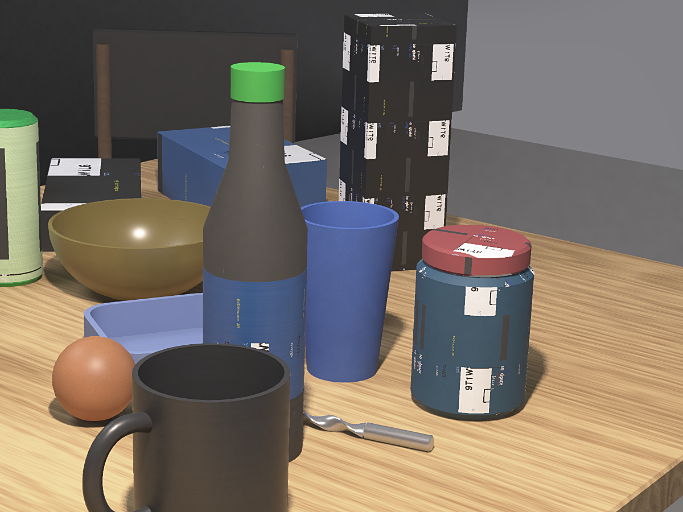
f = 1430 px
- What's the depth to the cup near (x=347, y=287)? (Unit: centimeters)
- approx. 93.5cm
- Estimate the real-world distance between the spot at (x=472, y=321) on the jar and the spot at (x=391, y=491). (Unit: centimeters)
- approx. 12.9cm
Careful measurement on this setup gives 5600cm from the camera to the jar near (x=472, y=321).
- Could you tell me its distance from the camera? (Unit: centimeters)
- I think there's been a mix-up: it looks like 88.3cm, not 5600cm.
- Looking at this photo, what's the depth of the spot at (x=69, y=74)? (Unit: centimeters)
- approx. 494.3cm
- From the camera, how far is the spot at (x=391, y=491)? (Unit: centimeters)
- approx. 81cm
